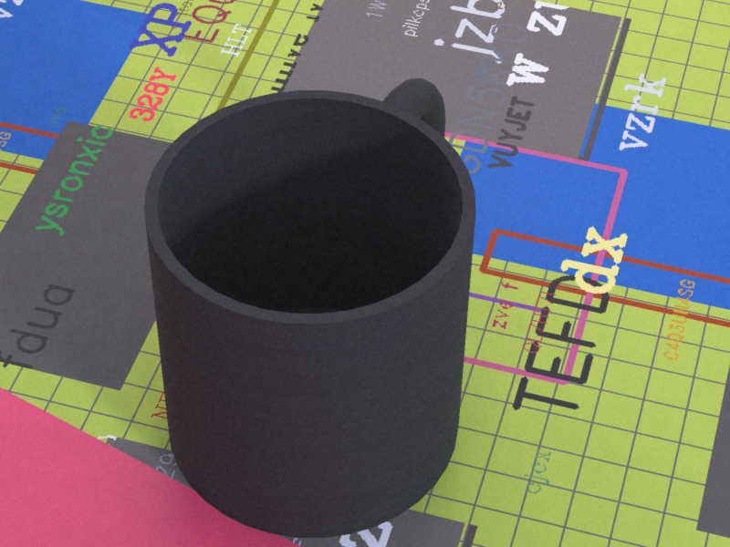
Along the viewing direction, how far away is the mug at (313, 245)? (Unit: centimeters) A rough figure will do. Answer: Its depth is about 47 cm.
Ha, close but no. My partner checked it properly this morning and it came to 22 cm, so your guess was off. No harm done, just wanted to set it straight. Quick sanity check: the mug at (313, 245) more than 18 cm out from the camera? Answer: Yep
